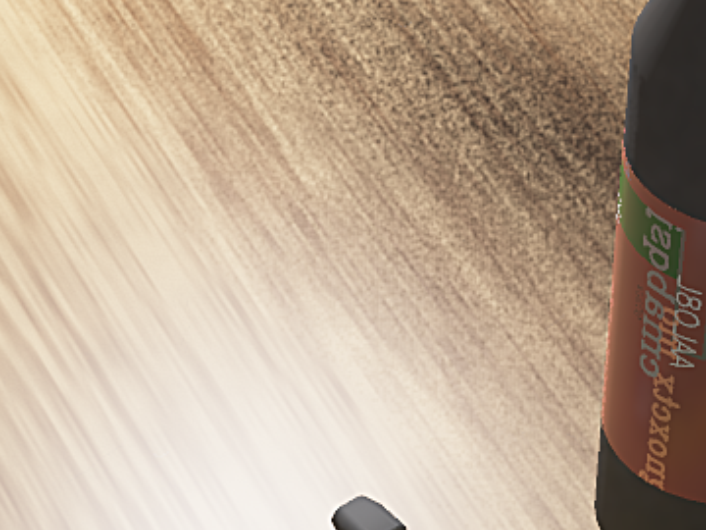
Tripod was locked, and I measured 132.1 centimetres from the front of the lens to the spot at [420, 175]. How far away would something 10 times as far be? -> 1321 centimetres
